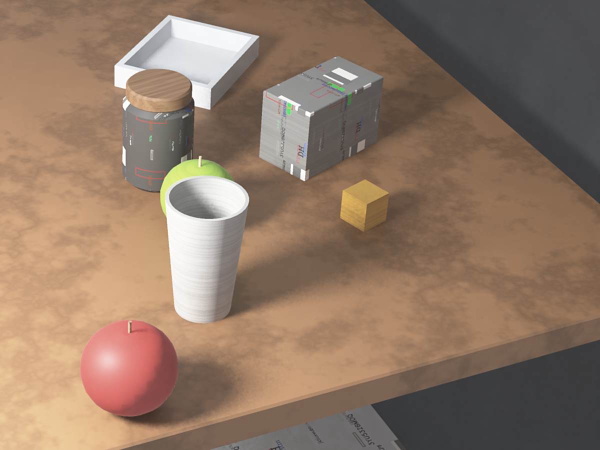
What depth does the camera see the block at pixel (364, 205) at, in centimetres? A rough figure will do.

approx. 141 centimetres

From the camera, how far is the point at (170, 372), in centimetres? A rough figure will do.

approx. 116 centimetres

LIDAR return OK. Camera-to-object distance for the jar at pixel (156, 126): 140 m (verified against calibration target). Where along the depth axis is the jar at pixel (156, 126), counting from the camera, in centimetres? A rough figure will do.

140 m can't be right. It looks like about 140 centimetres.

